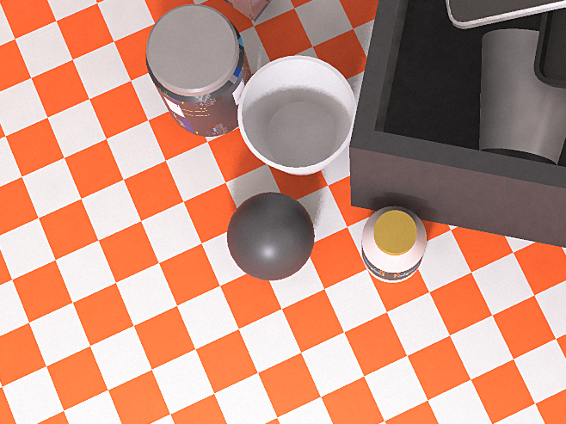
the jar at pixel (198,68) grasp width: 6.7 cm
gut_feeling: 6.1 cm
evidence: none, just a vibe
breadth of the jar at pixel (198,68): 6.7 cm
